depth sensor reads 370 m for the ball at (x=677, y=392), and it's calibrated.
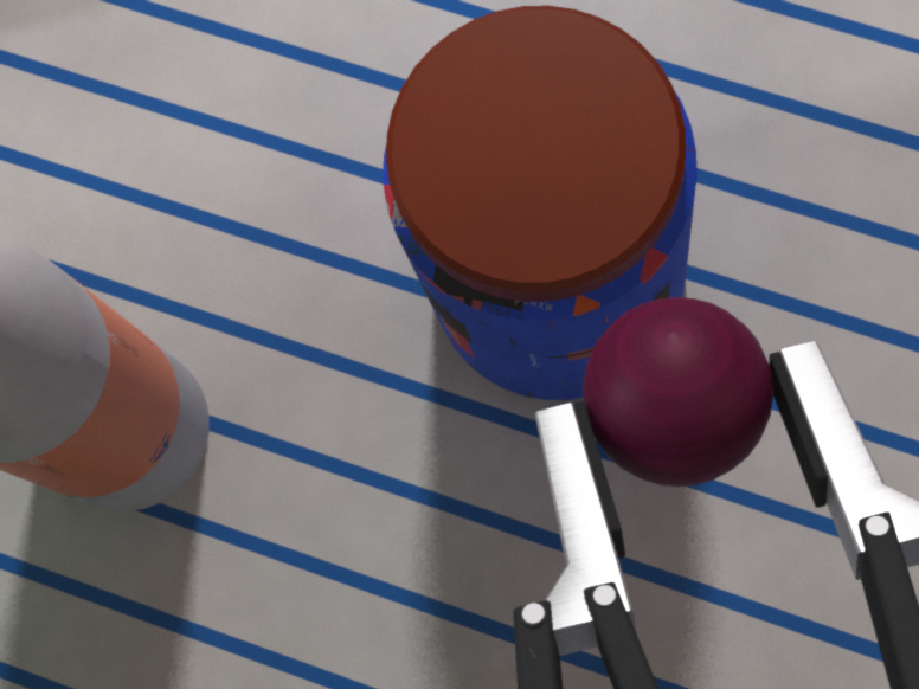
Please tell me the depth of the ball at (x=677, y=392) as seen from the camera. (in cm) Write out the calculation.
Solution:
370 m can't be right, so I'll go by the picture.
Actual size ≈ 4.1 cm
Endpoints: (589, 418), (768, 364)
Apparent size = √((768 − 589)² + (418 − 364)²) = 187 px
Focal length ≈ 1680 px
Depth = focal length × actual size ÷ apparent size = 1680 × 4.1 ÷ 187 = 36.8 cm
